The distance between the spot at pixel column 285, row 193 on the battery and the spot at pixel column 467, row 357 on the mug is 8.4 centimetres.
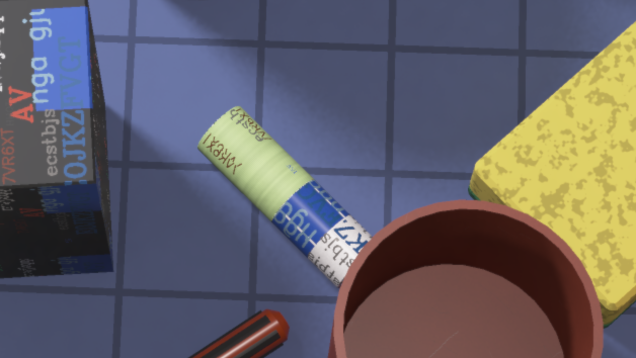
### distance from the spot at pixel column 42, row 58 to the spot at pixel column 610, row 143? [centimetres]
About 20.5 centimetres

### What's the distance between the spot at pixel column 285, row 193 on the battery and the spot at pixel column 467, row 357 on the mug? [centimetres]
8.4 centimetres

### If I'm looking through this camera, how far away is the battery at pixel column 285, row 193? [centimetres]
About 92.3 centimetres

